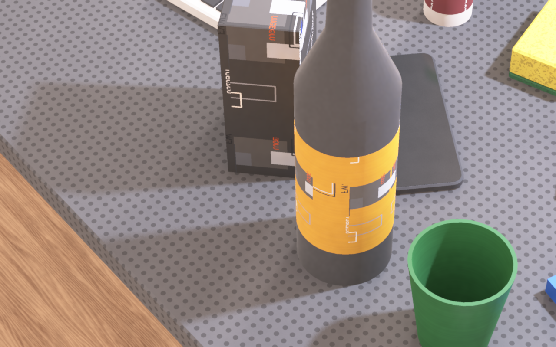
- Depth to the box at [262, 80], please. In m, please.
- Looks like 1.104m.
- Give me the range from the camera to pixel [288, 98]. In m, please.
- 1.115m.
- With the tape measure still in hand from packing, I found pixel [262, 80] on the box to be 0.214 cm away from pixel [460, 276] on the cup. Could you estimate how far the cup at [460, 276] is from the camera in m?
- About 1.073m from the camera.
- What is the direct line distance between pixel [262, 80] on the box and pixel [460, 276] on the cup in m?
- 0.214 cm can't be right. It looks like about 0.214m.
